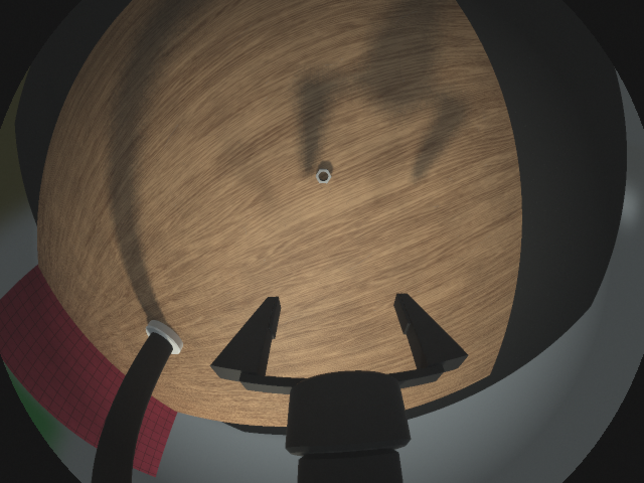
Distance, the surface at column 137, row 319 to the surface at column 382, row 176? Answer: 54.4 centimetres
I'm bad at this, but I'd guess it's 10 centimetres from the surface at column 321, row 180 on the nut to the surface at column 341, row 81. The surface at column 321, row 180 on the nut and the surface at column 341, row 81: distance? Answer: 9.8 centimetres
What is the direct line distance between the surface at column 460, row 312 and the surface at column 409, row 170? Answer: 24.5 centimetres
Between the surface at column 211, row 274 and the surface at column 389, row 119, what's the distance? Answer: 27.3 centimetres
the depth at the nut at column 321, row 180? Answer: 19.1 centimetres
